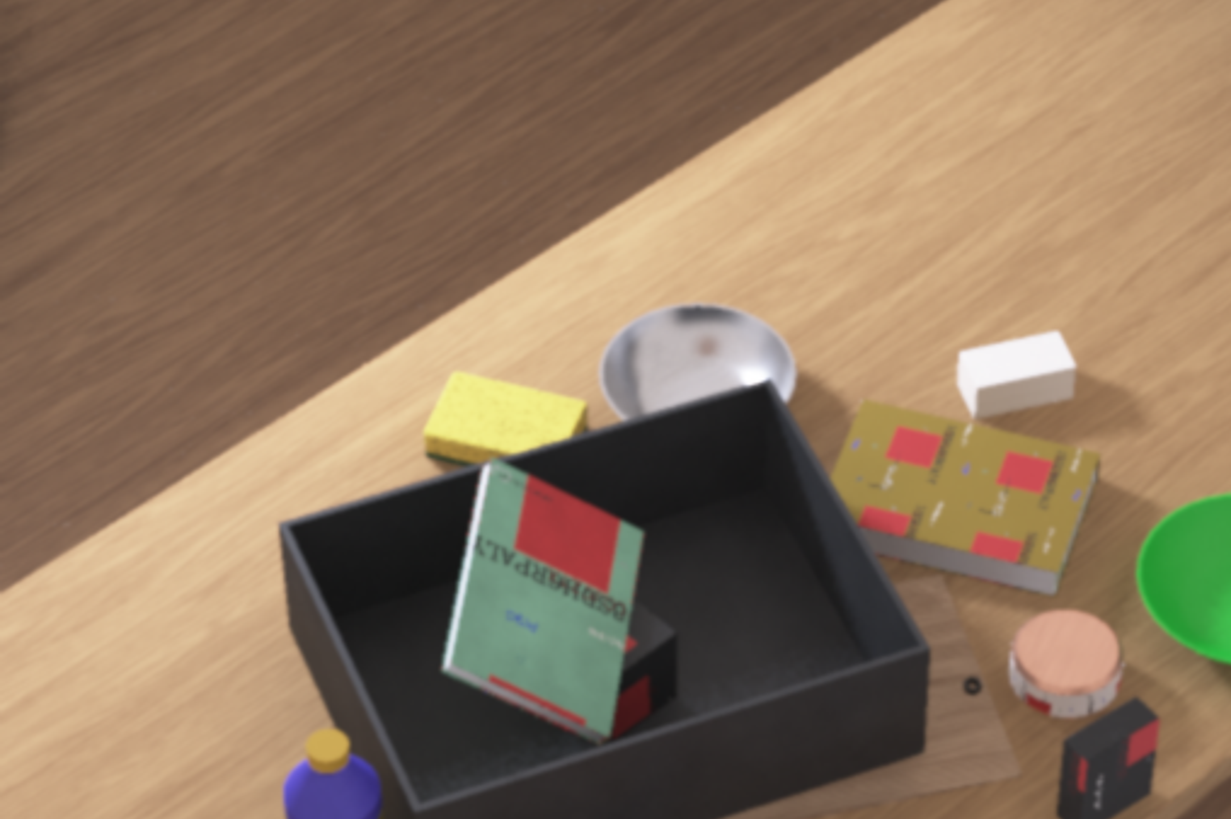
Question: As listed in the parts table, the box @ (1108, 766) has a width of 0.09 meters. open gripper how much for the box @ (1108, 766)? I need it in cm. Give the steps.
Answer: Real size = 9.0 cm, as given
There's nothing to calculate: the width is 9.0 cm.
